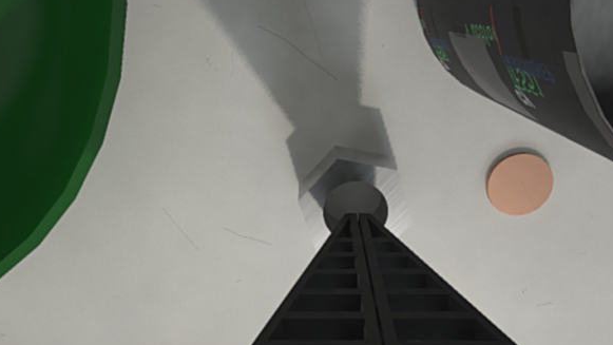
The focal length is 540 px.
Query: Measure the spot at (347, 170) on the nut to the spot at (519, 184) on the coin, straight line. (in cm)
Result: The vector from the spot at (347, 170) on the nut to the spot at (519, 184) on the coin has a length of 6.2 cm.
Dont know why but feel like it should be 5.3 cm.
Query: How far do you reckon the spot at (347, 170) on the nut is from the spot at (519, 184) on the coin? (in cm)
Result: The distance from the spot at (347, 170) on the nut to the spot at (519, 184) on the coin is 6.2 cm.
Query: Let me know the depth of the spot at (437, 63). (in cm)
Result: The camera sees the spot at (437, 63) at a depth of 17.4 cm.
